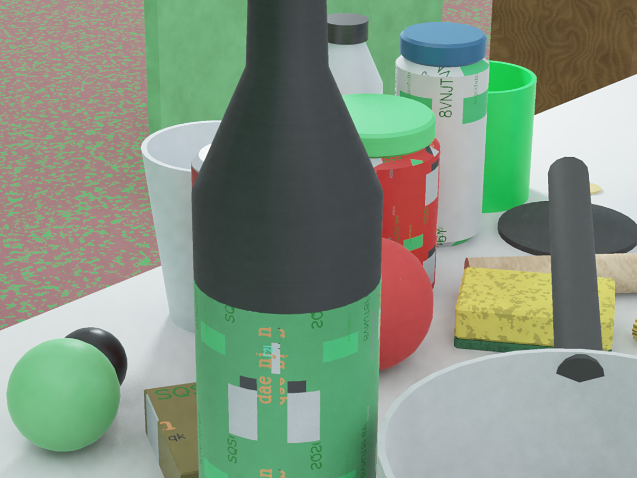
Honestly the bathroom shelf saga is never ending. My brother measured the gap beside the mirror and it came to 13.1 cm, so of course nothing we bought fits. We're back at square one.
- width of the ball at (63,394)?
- about 5.6 cm
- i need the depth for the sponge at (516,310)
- about 88.5 cm
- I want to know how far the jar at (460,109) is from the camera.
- about 98.9 cm
